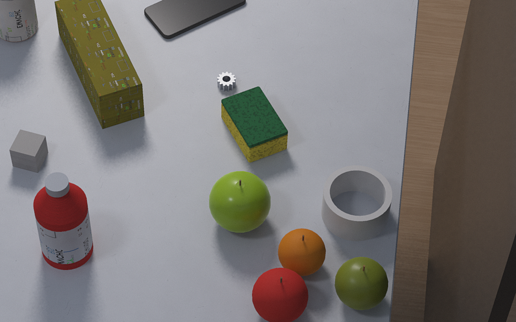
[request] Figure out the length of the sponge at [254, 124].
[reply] 0.1 meters
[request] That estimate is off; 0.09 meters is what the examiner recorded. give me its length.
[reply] 0.09 meters
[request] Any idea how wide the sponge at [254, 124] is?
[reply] 0.06 meters
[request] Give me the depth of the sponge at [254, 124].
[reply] 1.66 meters
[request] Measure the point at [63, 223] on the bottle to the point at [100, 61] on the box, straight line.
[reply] 0.27 meters
